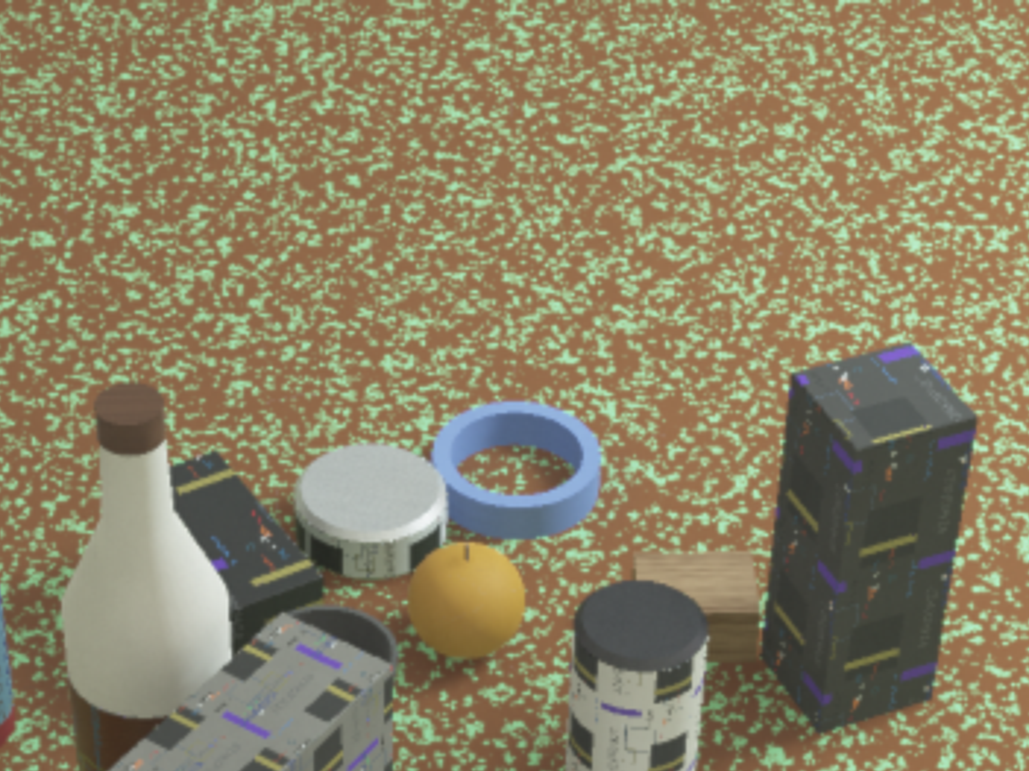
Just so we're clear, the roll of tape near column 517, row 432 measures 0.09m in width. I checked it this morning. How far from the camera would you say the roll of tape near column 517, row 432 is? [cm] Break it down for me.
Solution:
Actual size ~ 9.0 cm (as stated)
Edges: (438, 470), (599, 470)
Apparent size = 599 - 438 = 161 px
Focal length ~ 3020 px
Distance from the camera = focal length * actual size / apparent size = 3020 * 9.0 / 161 = 168.8 cm
